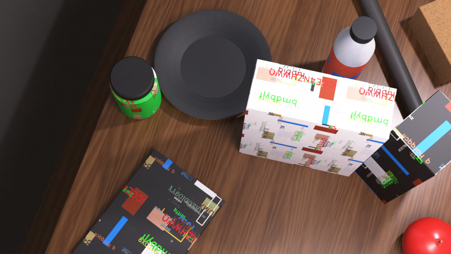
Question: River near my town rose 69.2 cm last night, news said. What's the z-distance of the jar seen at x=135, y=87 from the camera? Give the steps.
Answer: Real span ≈ 6.0 cm
Edges: (114, 97), (156, 77)
Span in the image = √((156 - 114)² + (97 - 77)²) = 47 px
Focal length ≈ 630 px
Distance from the camera = focal length × real span / span in the image = 630 × 6.0 / 47 = 80.4 cm
